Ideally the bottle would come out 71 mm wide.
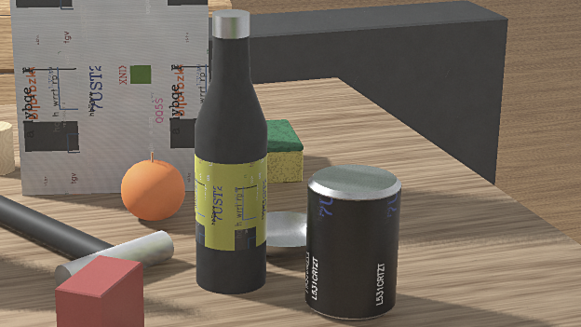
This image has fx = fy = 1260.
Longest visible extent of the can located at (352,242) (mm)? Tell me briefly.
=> Somewhere around 126 mm.
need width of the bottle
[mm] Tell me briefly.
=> About 58 mm.
